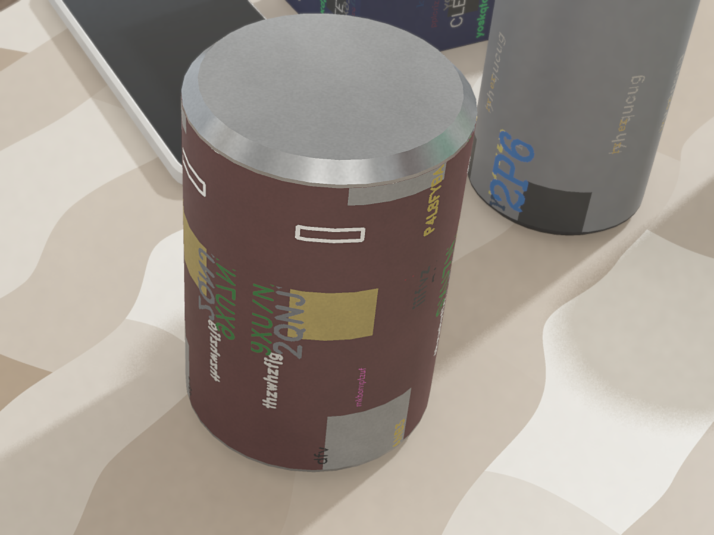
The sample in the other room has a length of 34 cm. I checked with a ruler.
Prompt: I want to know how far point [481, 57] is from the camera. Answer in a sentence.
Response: The range from the camera to point [481, 57] is 53.6 cm.

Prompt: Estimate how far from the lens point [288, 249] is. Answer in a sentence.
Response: Point [288, 249] is at a depth of 30 cm.

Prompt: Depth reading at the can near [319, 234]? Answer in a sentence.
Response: The can near [319, 234] is at a depth of 29.6 cm.

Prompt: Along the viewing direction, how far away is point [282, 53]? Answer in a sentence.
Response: Point [282, 53] is at a depth of 31.9 cm.

